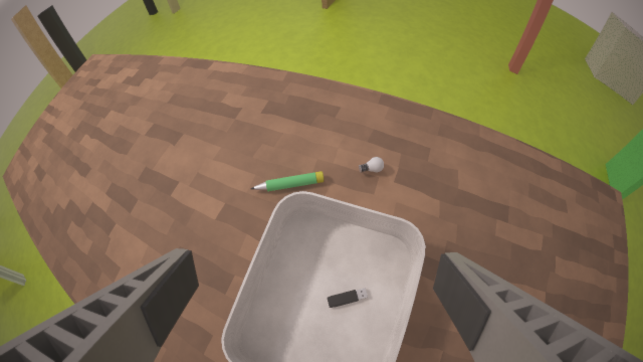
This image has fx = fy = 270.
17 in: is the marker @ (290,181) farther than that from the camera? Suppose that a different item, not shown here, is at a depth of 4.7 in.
no

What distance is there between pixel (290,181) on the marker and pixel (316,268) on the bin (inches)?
5 in

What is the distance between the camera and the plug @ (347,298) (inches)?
12 in

